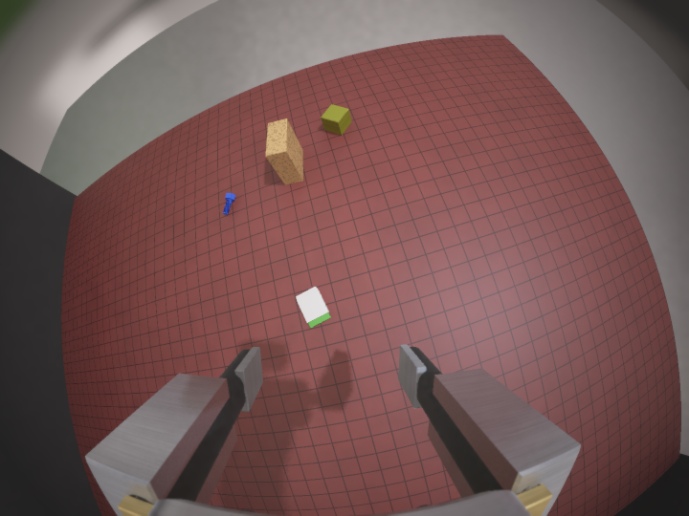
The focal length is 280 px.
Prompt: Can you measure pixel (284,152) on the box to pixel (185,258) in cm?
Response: 24.9 centimetres

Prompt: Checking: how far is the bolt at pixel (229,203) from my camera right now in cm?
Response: 43.1 centimetres

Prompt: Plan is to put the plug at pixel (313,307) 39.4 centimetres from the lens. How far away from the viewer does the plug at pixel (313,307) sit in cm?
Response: 36.4 centimetres

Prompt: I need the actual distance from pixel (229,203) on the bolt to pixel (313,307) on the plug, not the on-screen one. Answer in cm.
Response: 22.3 centimetres

